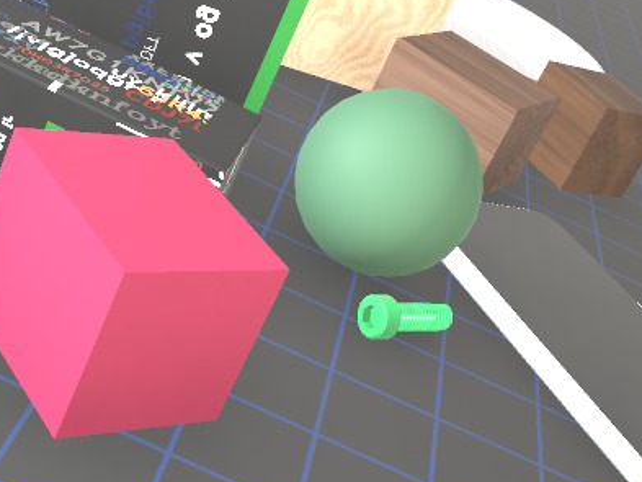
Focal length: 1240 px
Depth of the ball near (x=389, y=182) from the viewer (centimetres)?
The camera is 34.7 cm from the ball near (x=389, y=182).

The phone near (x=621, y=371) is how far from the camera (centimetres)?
Close to 38.1 cm.

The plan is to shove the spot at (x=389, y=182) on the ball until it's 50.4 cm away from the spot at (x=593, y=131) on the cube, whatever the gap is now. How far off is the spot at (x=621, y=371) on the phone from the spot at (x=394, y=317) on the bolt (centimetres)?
It's about 8.2 cm.

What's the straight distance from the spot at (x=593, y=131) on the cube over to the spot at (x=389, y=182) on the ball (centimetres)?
About 19.3 cm apart.

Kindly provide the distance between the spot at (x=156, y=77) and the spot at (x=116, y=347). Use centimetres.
About 11.3 cm.

